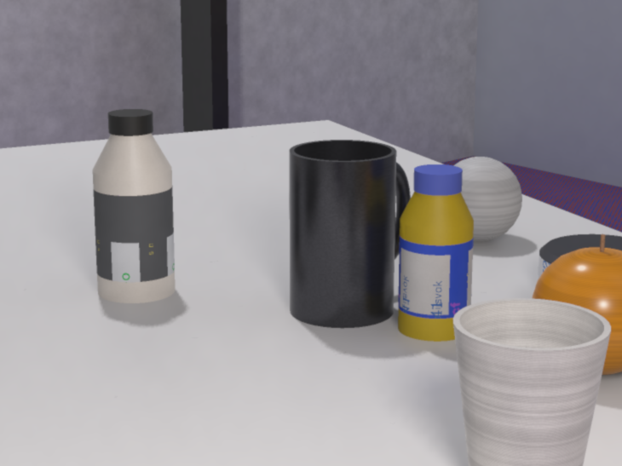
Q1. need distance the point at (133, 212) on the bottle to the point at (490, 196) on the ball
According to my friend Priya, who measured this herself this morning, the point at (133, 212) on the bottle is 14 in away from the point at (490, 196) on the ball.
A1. 14 in

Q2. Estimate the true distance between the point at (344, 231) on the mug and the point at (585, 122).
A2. About 194.7 in

